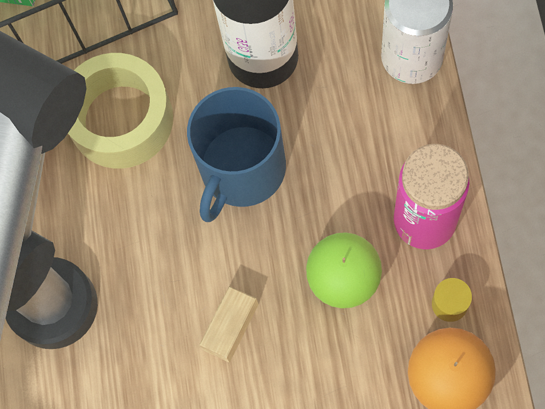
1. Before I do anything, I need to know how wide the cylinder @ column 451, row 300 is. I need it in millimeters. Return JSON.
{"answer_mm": 36}
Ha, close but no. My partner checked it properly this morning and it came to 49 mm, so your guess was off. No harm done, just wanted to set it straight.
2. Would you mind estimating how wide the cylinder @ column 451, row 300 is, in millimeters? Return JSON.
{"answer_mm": 49}
